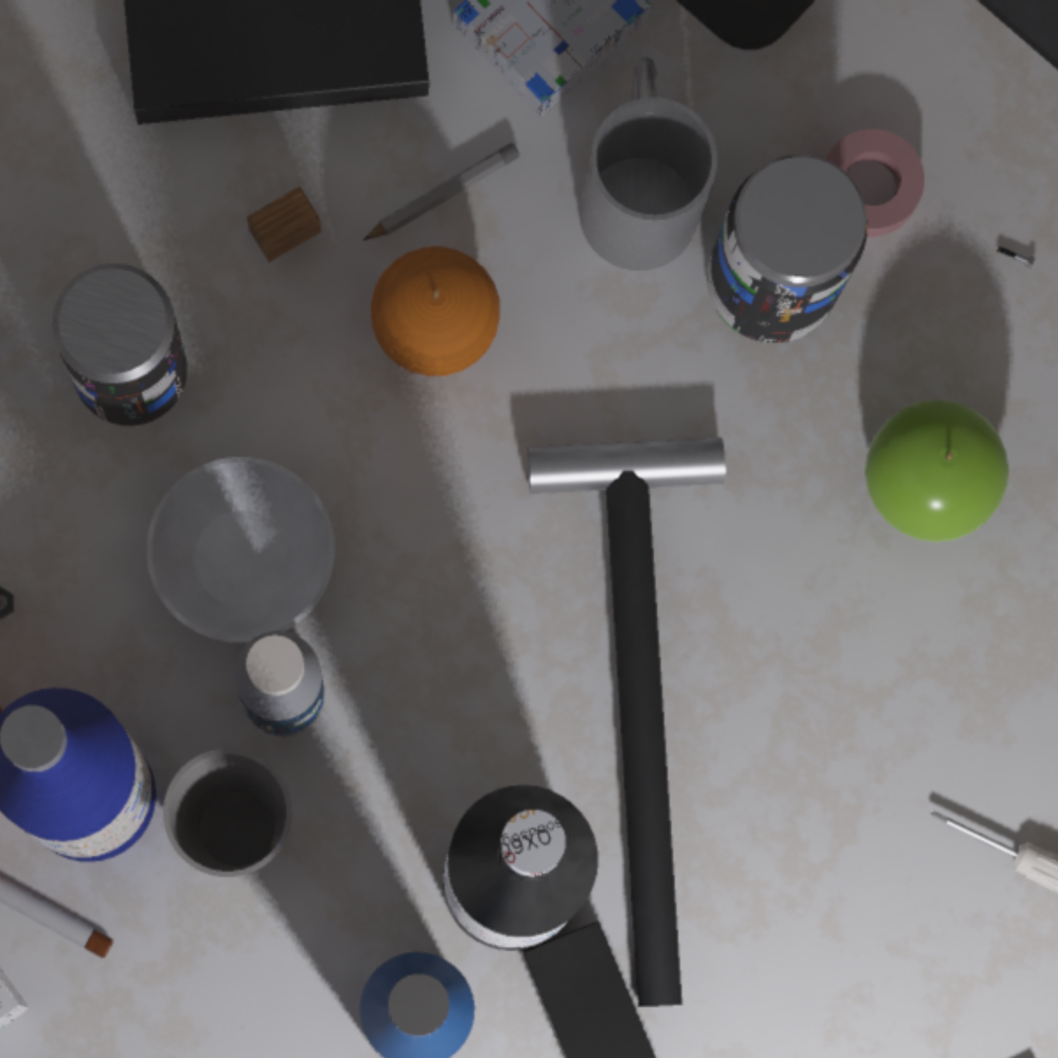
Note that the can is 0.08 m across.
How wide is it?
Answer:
The stated value is 0.08 m.
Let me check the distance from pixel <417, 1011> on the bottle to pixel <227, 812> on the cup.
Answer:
Straight line: 0.35 m.
